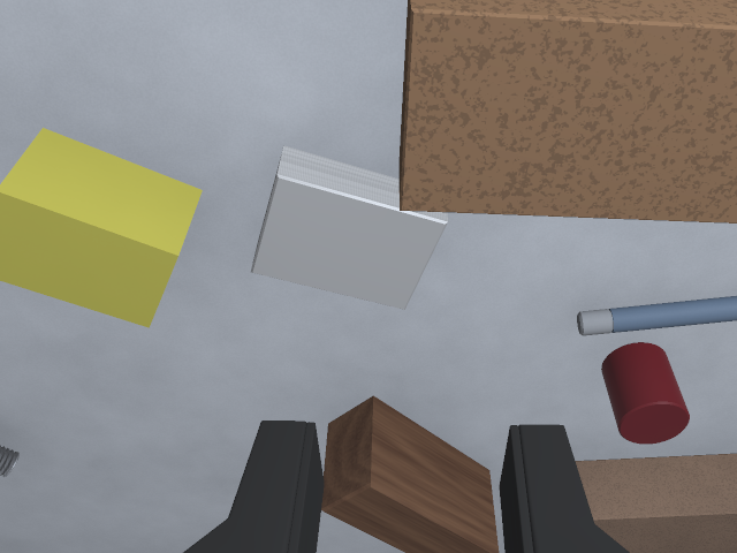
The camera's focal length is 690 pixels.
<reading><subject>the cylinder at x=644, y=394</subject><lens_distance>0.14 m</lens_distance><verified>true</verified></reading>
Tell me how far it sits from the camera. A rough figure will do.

The stated value is 0.14 m.

